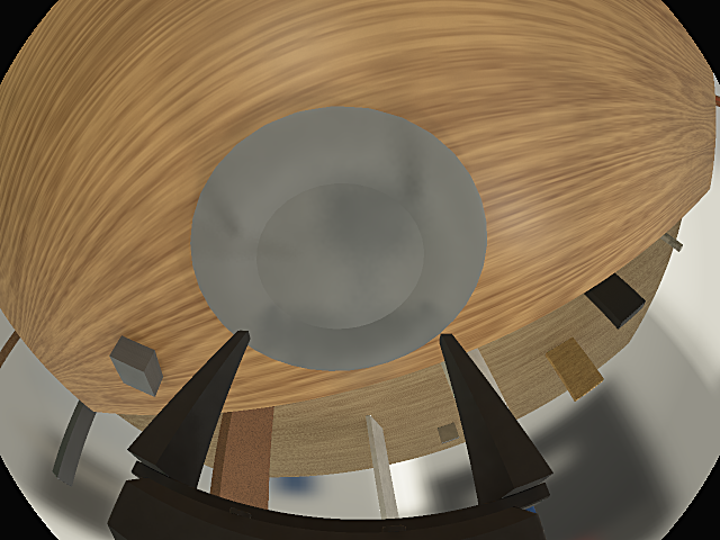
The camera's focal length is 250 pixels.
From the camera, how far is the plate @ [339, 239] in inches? 6.1 inches
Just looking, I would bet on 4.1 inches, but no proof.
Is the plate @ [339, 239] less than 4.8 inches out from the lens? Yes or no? No
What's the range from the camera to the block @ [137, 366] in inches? 6.9 inches
